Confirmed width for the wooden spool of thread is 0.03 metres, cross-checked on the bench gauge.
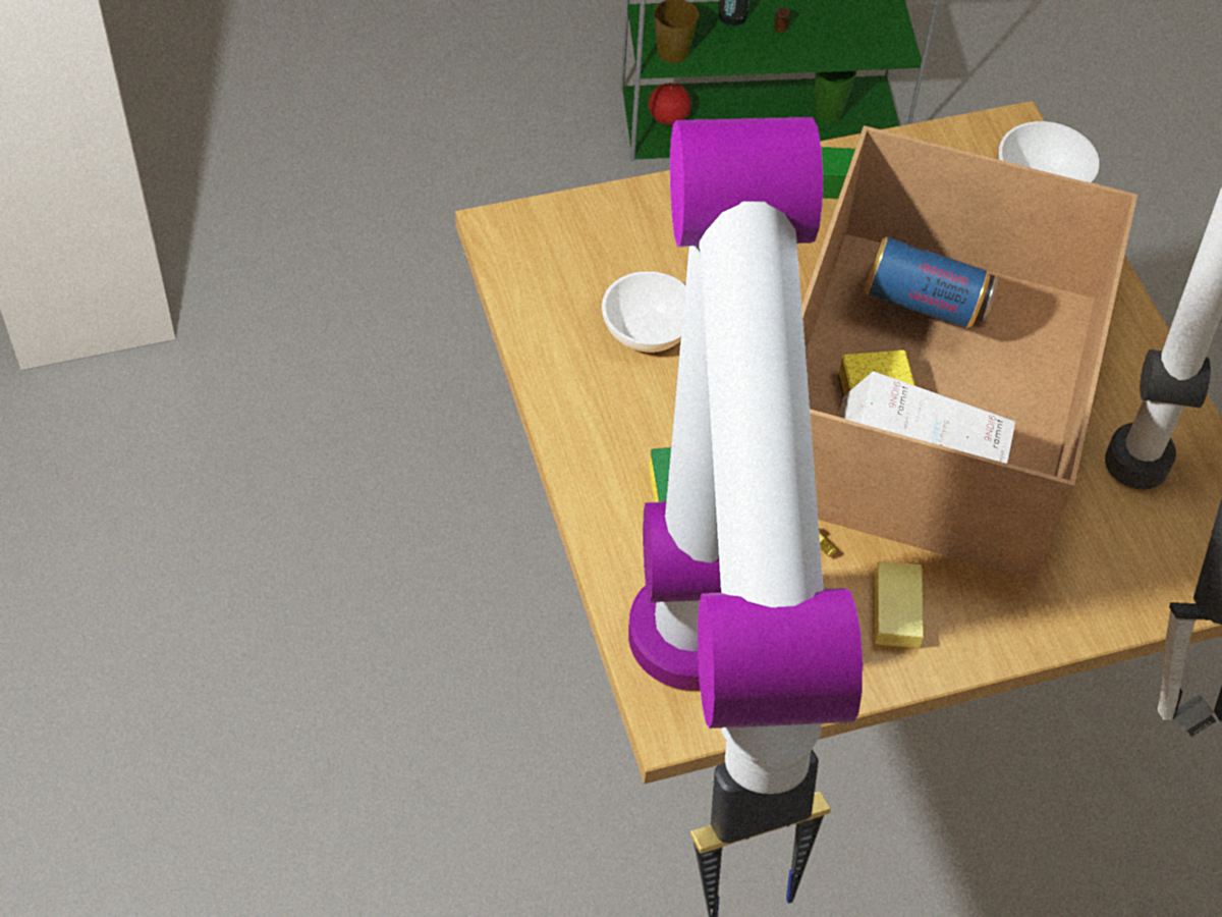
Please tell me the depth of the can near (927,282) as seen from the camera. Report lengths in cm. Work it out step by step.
True size ≈ 12.2 cm
Edges: (872, 264), (981, 301)
Size in pixels = √((981 - 872)² + (301 - 264)²) = 115 px
Focal length ≈ 1920 px
Distance from the camera = focal length · true size / size in pixels = 1920 · 12.2 / 115 = 203.7 cm
